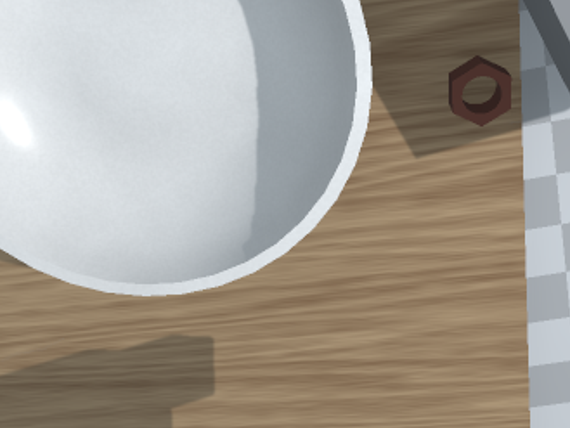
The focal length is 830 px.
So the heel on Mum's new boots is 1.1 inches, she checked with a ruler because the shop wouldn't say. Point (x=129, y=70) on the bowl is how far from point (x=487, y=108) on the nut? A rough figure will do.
3 inches

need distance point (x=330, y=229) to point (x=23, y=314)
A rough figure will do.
3 inches

